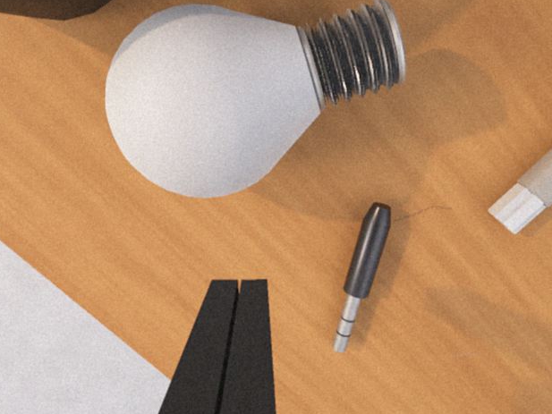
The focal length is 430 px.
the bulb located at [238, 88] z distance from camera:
10.8 centimeters
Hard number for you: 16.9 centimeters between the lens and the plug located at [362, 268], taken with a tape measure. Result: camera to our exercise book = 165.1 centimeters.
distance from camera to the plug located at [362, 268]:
16.9 centimeters
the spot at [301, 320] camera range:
19.1 centimeters
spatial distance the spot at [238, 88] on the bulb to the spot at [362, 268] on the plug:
9.3 centimeters
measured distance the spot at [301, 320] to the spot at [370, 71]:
11.5 centimeters
